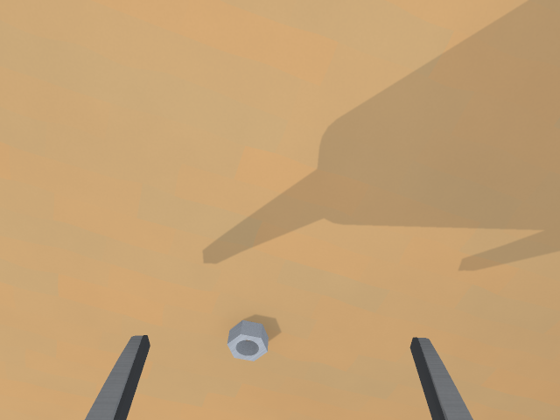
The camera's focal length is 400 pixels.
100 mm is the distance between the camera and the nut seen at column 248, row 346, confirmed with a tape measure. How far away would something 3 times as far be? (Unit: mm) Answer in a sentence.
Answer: That would be 300 mm.
